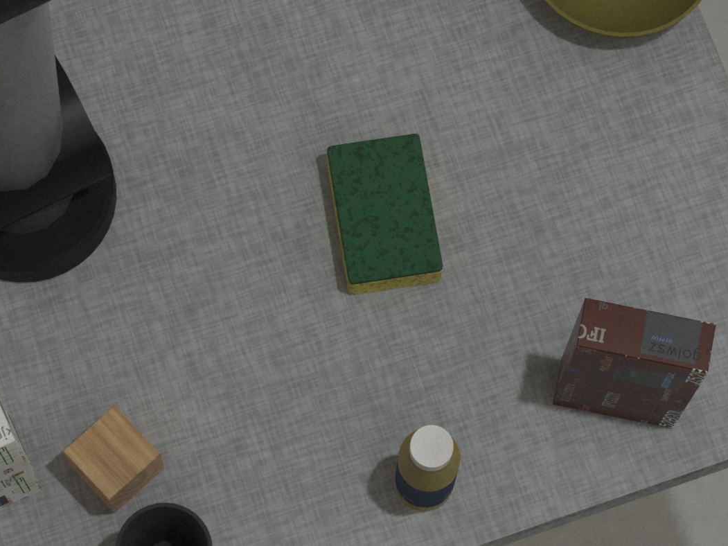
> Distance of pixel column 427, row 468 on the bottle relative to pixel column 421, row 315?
Approx. 0.6 feet.
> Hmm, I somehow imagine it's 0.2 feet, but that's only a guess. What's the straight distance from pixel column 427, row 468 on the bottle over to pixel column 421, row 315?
Approx. 0.6 feet.
